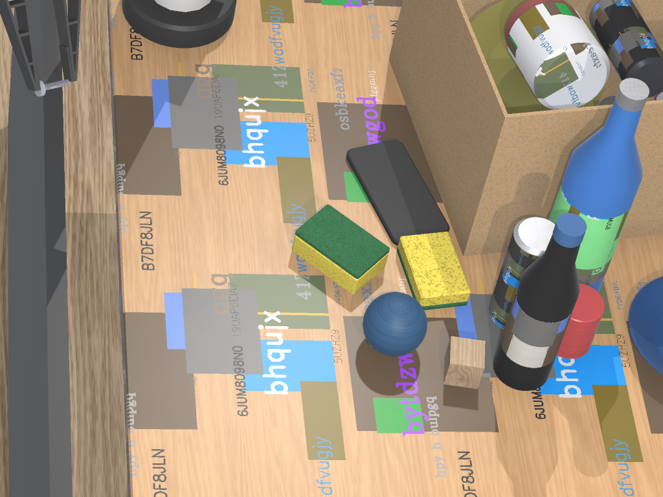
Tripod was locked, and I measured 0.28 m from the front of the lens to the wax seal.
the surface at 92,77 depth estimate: 3.6 m
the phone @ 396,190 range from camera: 2.5 m
